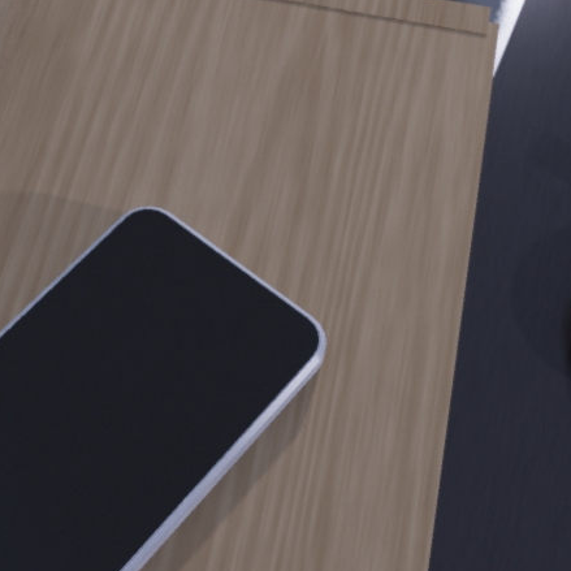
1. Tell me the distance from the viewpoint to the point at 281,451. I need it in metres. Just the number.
0.33
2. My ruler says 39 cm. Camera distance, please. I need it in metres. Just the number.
0.39
